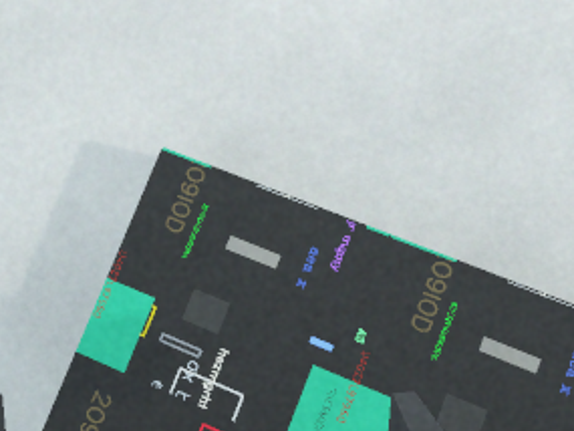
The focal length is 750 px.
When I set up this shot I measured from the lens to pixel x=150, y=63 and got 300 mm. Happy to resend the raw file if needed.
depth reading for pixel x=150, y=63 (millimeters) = 300
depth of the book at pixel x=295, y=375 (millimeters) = 256
